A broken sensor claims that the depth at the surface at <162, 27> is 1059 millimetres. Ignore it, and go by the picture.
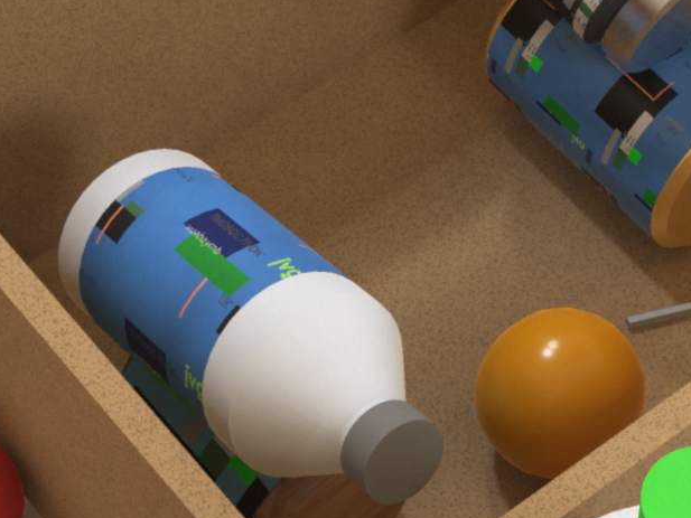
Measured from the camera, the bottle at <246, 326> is 797 millimetres away.
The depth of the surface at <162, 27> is 966 millimetres.
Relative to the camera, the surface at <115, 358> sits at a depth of 987 millimetres.
